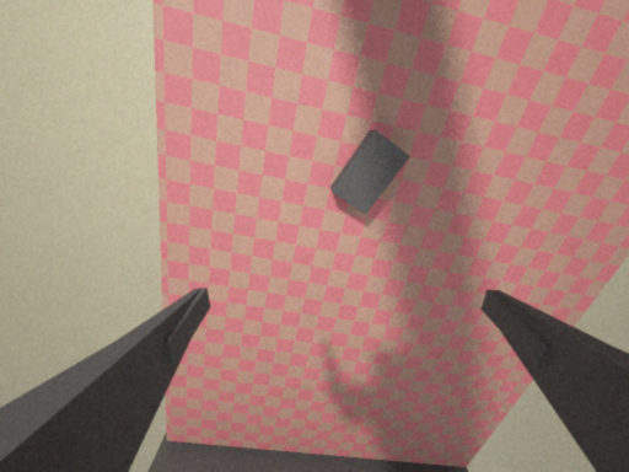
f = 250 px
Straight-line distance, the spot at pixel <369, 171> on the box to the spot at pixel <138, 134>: 95.6 centimetres.
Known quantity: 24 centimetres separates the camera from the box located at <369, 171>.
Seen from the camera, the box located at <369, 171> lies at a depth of 24 centimetres.
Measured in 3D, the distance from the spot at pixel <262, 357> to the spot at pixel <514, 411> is 195.1 centimetres.
